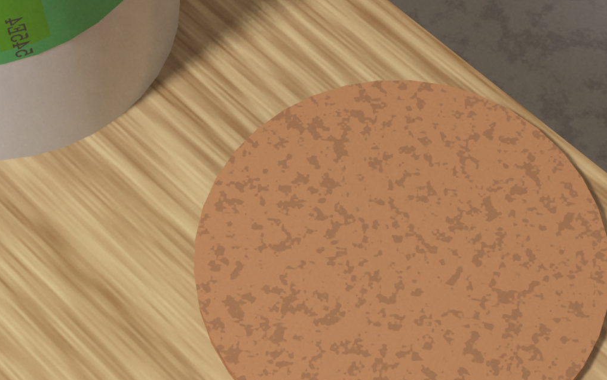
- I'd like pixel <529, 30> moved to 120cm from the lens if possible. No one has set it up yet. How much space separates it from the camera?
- It's about 149.9cm away.
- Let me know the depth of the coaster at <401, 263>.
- Roughly 33.2cm.
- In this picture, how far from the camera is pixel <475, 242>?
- 33.4cm from the camera.
